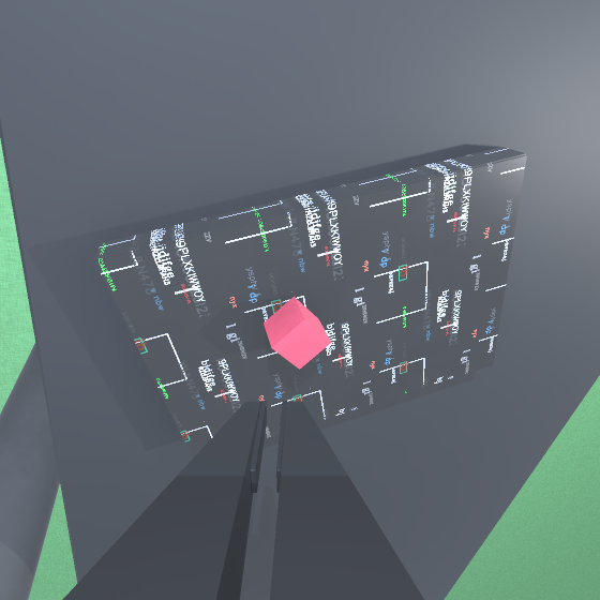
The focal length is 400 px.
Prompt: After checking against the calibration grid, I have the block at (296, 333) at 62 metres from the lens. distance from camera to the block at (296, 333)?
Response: About 0.219 metres, going by the photo. Is 62 metres a typo?

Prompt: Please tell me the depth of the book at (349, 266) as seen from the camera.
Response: ~0.235 metres

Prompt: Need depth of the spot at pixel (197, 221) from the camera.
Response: ~0.218 metres

